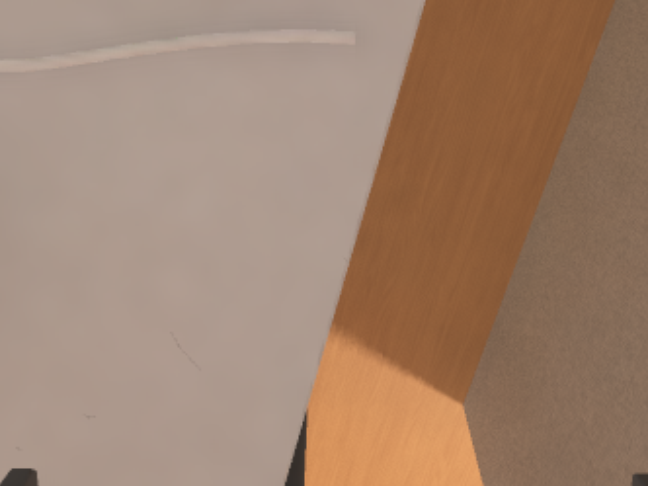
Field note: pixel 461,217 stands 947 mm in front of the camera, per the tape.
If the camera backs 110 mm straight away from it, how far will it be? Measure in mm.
Going by the figure you gave, it's 1057 mm.
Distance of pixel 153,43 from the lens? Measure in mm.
That's 290 mm.
